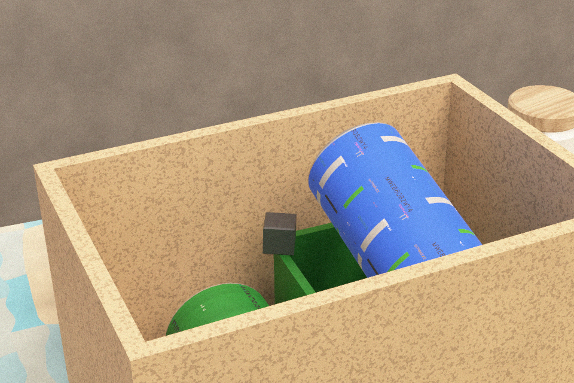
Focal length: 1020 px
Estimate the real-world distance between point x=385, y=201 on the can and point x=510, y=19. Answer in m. 0.783 m
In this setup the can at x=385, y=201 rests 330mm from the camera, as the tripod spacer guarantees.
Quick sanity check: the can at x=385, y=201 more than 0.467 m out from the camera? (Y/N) N
